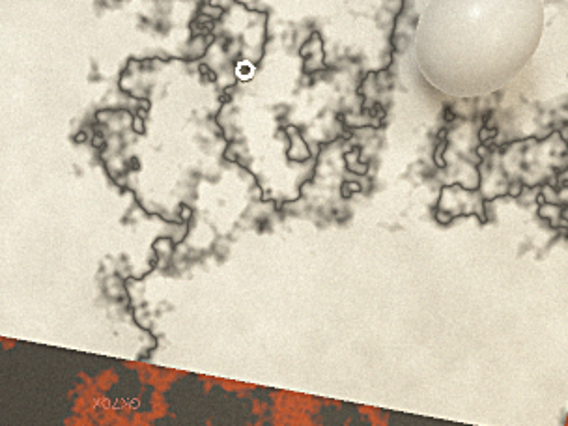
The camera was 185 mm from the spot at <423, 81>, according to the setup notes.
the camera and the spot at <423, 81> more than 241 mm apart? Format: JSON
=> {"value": false}
